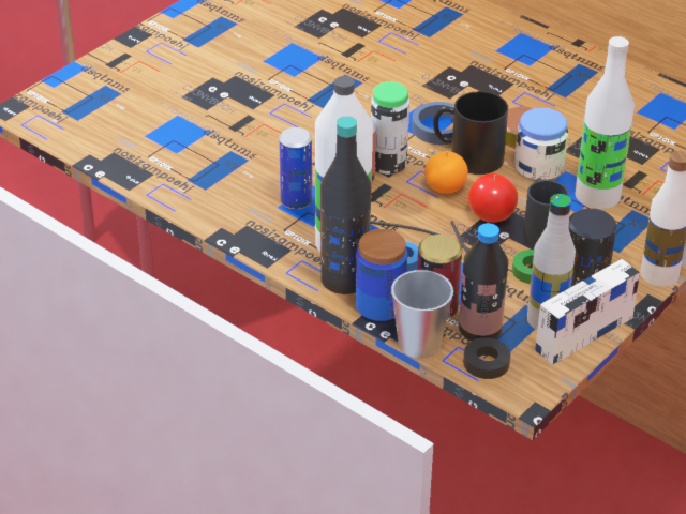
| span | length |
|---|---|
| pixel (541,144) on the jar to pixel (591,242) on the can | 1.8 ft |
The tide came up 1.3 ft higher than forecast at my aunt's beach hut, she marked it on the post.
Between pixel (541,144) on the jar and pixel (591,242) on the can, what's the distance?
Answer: 1.8 ft
